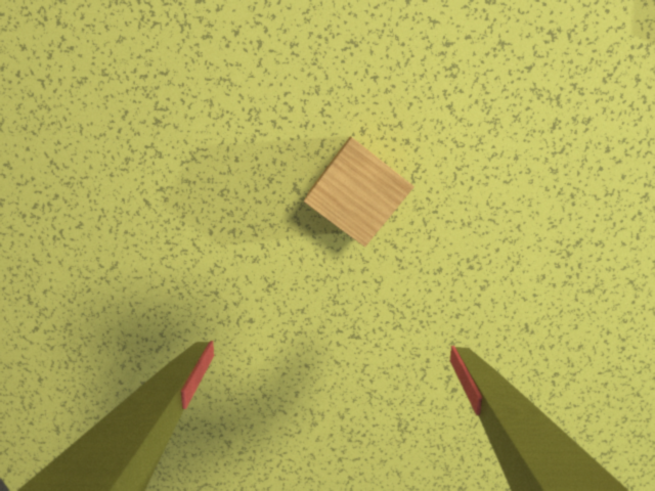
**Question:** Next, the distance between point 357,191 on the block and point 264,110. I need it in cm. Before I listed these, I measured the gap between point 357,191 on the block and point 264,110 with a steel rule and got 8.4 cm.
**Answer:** Straight line: 8.4 cm.

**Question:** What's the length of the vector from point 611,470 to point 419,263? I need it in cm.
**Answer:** It comes to 22.8 cm.

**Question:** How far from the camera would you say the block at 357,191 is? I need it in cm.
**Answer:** Depth: 23.2 cm.

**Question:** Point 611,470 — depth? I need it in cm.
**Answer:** The depth is 32.6 cm.

